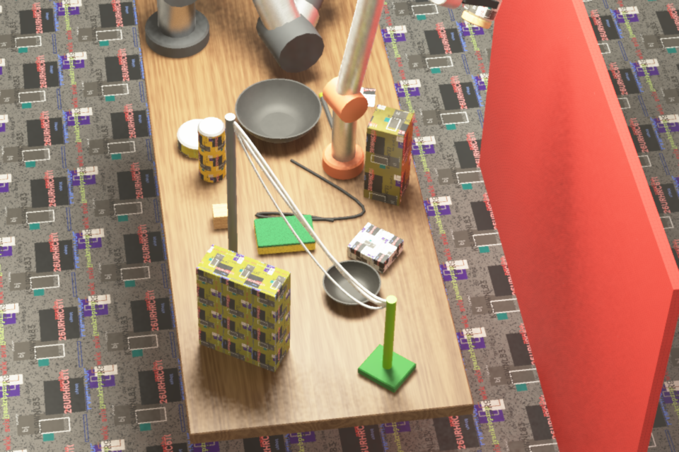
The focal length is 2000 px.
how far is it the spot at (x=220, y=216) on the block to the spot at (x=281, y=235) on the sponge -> I get 0.12 meters.
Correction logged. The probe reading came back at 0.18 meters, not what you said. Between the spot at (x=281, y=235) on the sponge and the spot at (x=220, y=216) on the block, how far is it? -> I get 0.18 meters.
